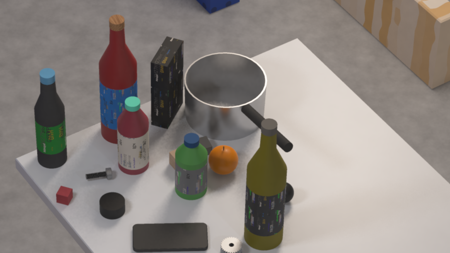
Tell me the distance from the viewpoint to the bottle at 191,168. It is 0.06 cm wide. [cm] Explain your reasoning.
0.06 cm can't be right, so I'll go by the picture.
Physical span ≈ 6.3 cm
Endpoints: (175, 166), (207, 166)
Span in pixels = 207 - 175 = 32 px
Focal length ≈ 1790 px
Depth = focal length × physical span / span in pixels = 1790 × 6.3 / 32 = 352.4 cm
